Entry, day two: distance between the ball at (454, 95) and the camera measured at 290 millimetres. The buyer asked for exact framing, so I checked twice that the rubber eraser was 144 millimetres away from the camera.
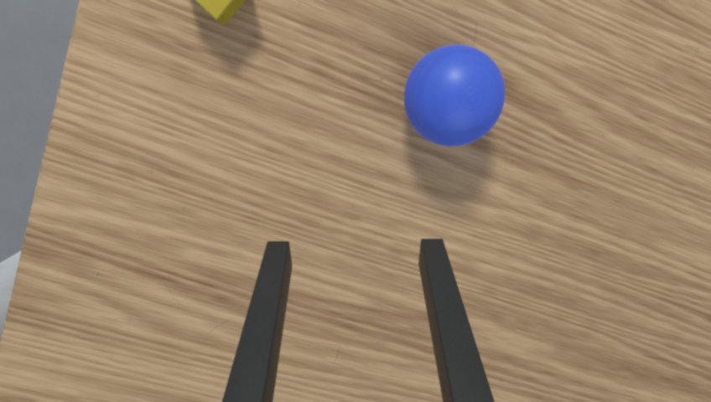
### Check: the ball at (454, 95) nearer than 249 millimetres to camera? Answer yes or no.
No

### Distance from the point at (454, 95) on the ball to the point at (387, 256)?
157 millimetres

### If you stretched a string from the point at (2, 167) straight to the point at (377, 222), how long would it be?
1500 millimetres

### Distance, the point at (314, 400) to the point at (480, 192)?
244 millimetres

